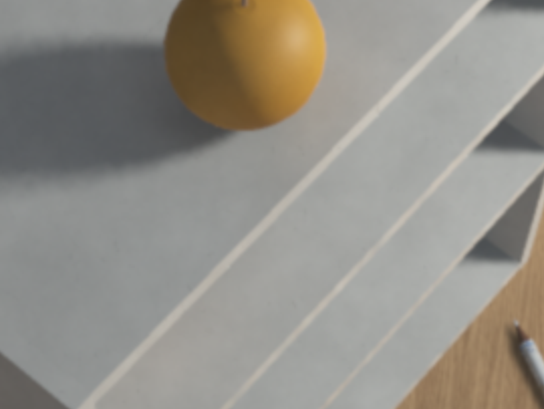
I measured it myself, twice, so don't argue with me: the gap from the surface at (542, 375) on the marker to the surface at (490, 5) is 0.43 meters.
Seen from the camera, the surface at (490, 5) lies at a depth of 1.32 meters.
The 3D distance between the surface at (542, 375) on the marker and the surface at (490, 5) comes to 0.43 meters.
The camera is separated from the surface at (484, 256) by 1.664 meters.
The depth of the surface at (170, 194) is 0.999 meters.
